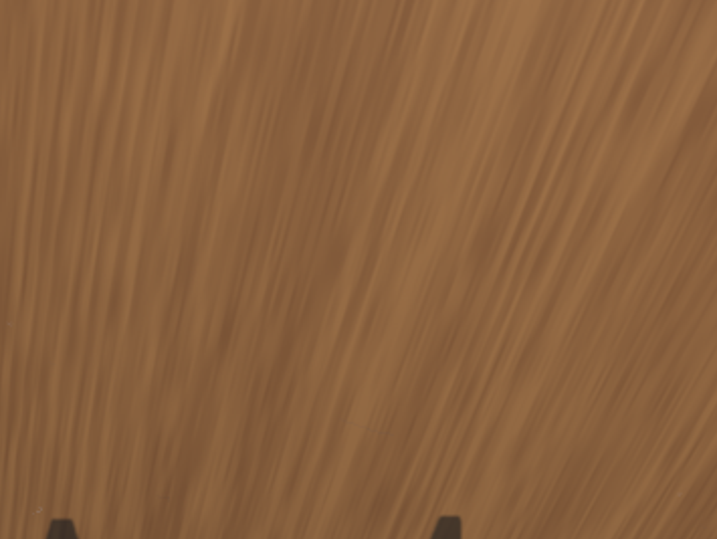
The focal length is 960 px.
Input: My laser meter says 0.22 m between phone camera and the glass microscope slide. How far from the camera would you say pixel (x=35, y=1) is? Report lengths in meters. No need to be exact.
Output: 0.22
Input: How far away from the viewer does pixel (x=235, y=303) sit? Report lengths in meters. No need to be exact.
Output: 0.26
